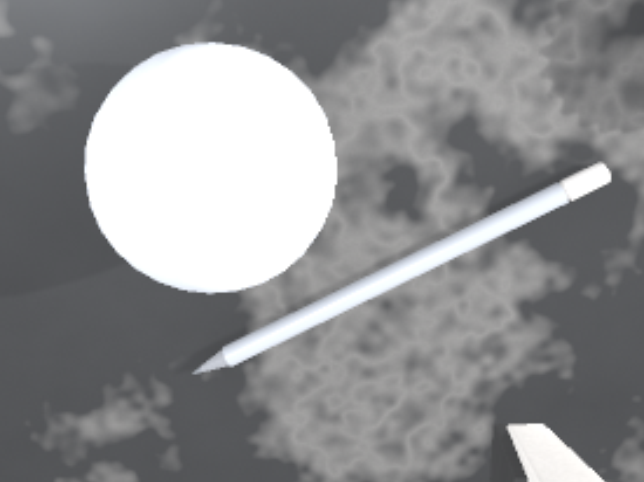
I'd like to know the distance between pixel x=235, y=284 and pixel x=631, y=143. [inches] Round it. 5
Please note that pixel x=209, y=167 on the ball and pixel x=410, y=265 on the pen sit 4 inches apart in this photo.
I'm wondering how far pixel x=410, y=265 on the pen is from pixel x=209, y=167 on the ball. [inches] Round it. 4
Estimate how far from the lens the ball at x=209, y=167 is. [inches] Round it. 9
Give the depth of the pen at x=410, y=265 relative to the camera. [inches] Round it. 12
